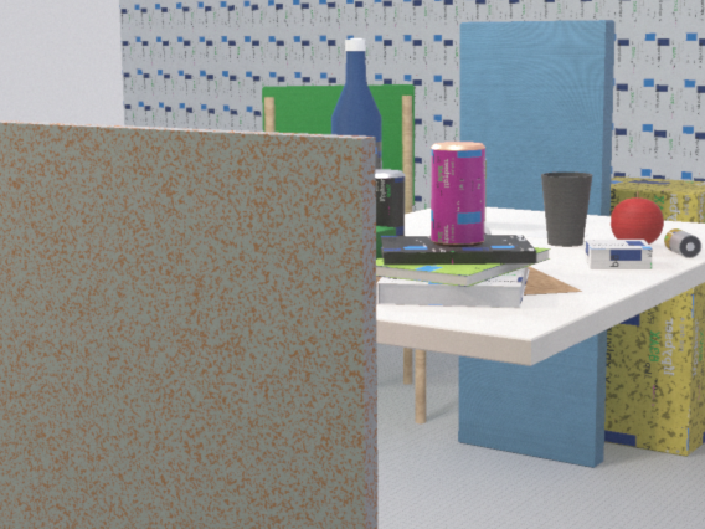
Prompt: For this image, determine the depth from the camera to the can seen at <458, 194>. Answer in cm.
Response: 156.6

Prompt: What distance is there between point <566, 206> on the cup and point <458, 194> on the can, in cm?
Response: 37.5

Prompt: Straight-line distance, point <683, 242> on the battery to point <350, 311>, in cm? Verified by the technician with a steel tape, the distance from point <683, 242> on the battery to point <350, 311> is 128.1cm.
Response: 128.1

